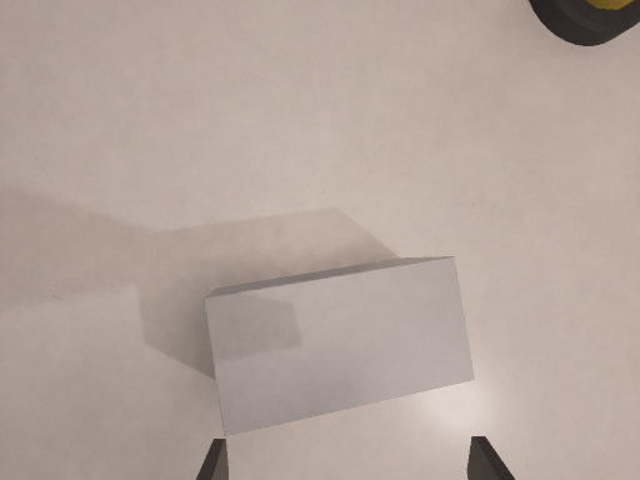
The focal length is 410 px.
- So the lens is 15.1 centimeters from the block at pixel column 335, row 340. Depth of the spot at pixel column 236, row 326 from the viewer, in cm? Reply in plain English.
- The depth is 14.5 centimeters.
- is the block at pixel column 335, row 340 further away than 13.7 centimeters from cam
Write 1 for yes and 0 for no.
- 1
